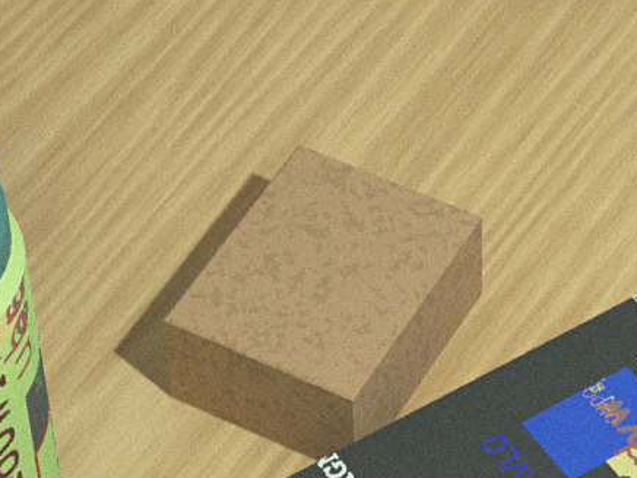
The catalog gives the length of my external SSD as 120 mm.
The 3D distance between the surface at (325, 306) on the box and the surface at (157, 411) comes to 67 mm.
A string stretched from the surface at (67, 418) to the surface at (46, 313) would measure 44 mm.
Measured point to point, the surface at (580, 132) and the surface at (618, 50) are 41 mm apart.
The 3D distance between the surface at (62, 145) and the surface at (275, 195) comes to 103 mm.
